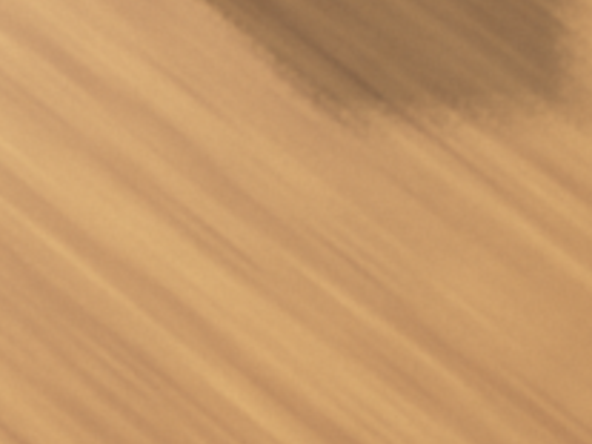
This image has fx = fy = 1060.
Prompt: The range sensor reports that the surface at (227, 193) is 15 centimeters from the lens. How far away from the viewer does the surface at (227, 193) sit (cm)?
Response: I'll go with the given 15 centimeters.

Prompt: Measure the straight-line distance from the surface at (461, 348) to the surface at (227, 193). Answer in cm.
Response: It comes to 3.9 centimeters.

